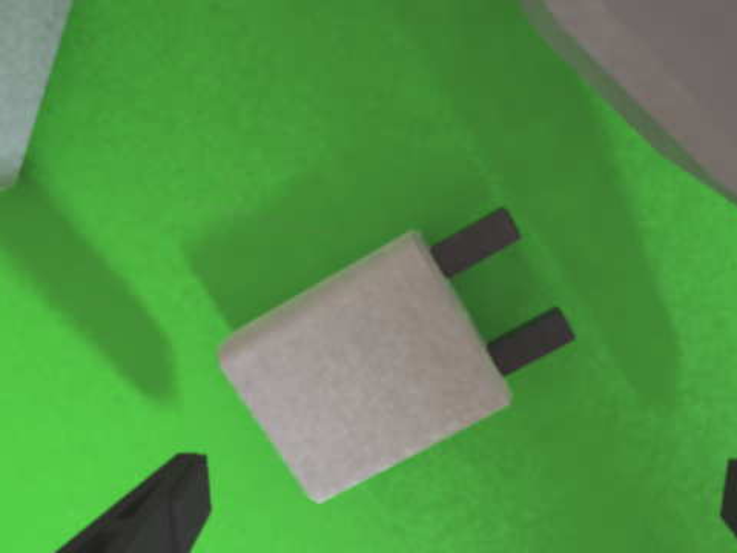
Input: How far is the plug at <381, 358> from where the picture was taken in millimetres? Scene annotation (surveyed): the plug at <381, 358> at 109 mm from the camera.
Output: 109 mm
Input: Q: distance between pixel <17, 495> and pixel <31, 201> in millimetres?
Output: 65 mm
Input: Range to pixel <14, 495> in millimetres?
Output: 138 mm
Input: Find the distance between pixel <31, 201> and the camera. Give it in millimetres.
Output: 123 mm
